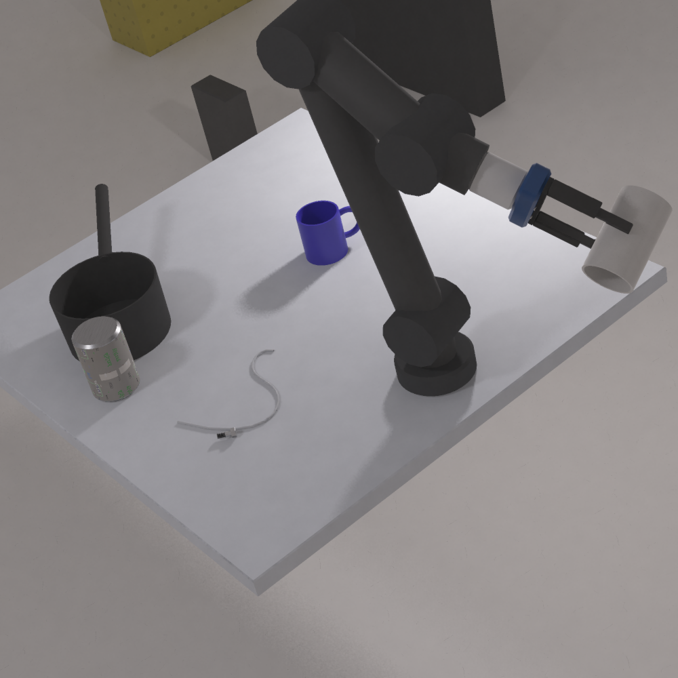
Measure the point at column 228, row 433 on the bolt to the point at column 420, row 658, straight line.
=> 3 feet.
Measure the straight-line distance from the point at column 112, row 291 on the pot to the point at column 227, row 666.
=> 2.9 feet.
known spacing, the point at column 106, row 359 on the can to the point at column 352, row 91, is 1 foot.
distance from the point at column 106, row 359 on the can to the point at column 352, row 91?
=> 1 foot.
